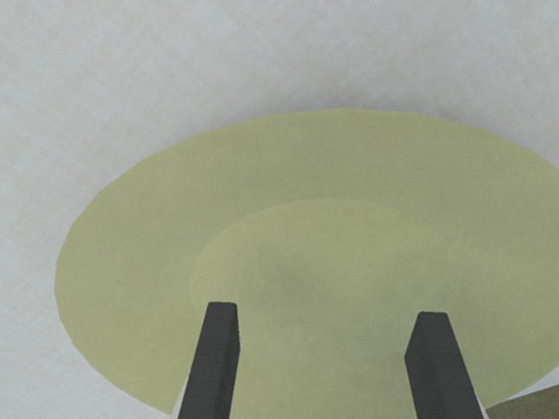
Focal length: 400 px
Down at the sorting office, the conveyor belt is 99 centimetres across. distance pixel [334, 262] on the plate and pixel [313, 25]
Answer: 9 centimetres
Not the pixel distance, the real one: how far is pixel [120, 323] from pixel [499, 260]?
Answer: 15.4 centimetres
